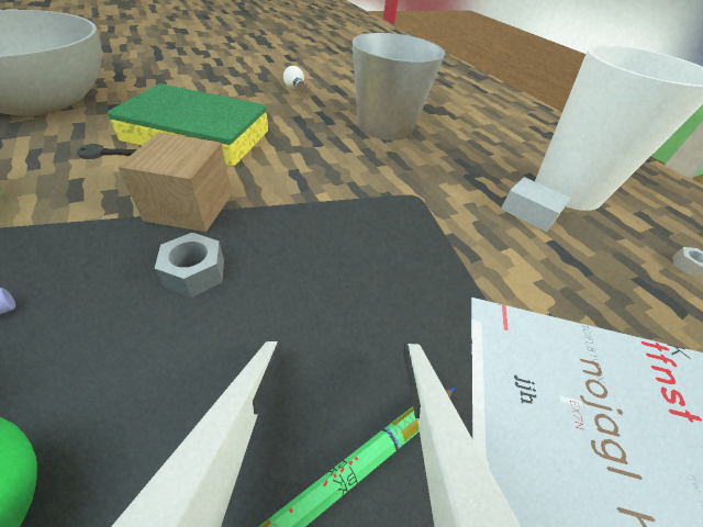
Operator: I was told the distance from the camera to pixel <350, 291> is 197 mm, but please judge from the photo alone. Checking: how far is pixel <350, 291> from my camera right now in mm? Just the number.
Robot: 208
